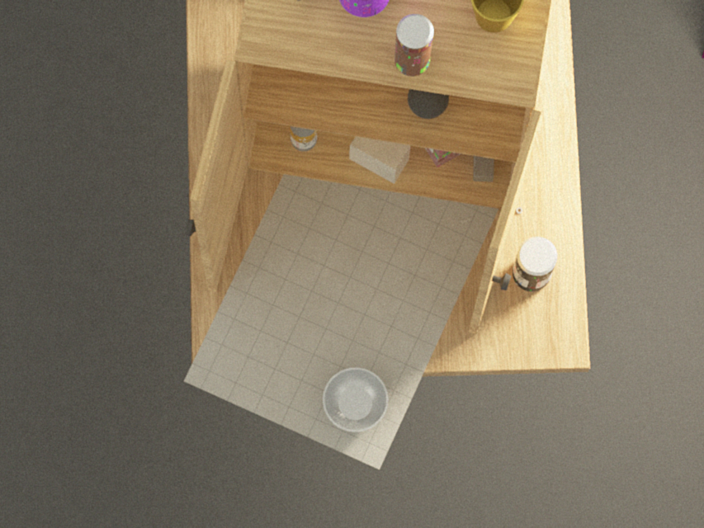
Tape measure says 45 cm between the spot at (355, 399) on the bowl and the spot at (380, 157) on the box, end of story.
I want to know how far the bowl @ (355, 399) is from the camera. Approx. 453 cm.
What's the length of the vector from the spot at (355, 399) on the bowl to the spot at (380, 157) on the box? 45 cm.
